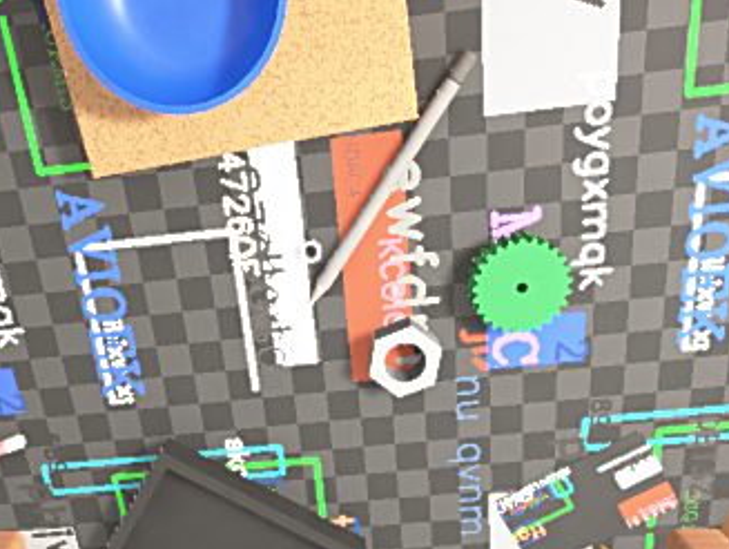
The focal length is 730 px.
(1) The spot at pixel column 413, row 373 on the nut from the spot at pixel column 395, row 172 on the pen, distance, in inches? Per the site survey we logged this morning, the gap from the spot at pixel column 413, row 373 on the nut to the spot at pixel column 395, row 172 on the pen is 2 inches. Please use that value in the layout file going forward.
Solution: 2
